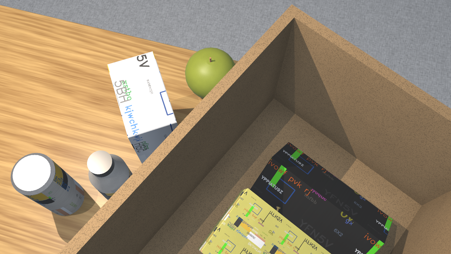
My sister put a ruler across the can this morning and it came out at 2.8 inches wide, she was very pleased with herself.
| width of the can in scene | 2.8 inches |
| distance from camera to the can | 27.7 inches |
